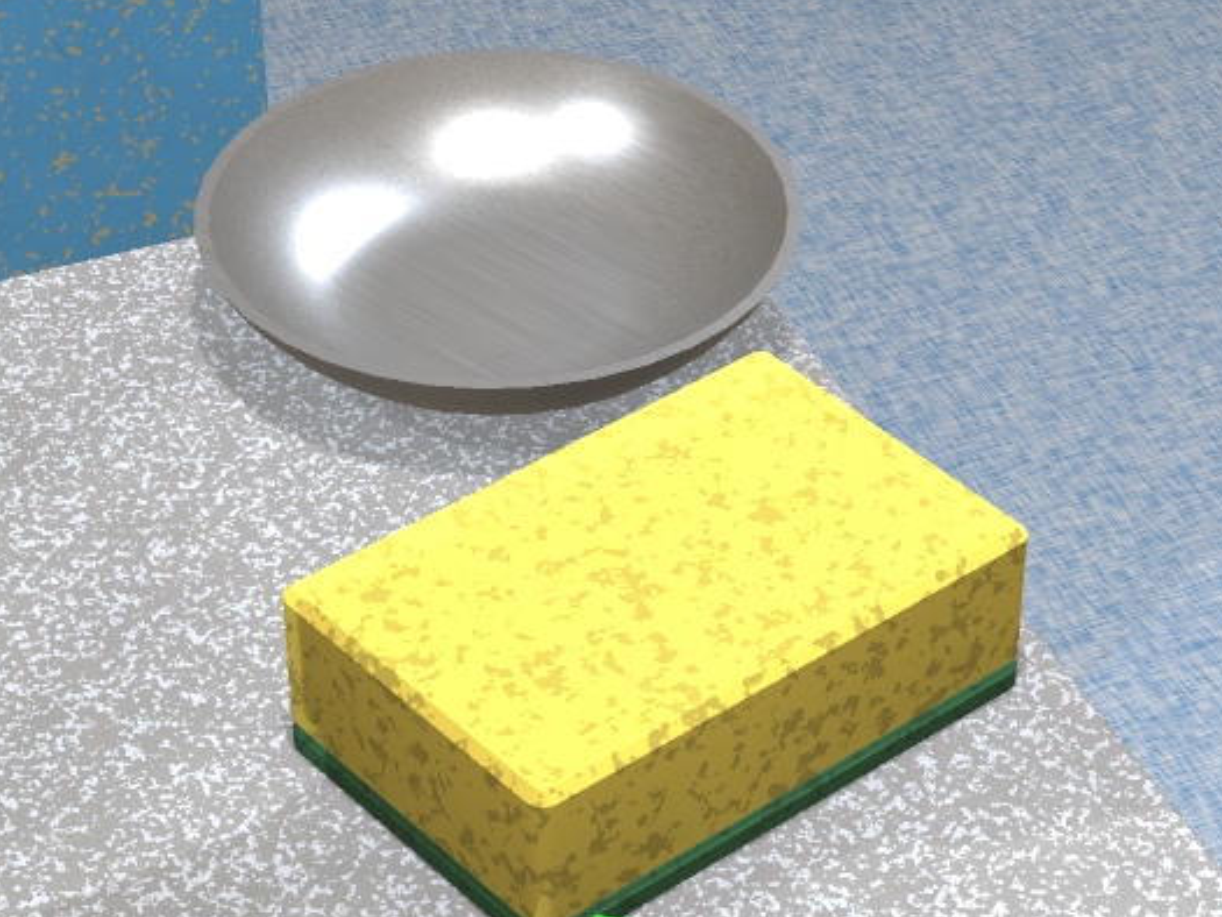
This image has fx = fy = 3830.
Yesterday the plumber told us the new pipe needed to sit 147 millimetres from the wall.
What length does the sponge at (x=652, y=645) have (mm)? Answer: 121 millimetres
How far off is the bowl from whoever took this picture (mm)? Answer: 818 millimetres
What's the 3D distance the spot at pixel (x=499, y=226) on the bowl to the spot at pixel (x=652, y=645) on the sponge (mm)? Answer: 184 millimetres
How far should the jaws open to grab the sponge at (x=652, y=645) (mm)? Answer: 81 millimetres
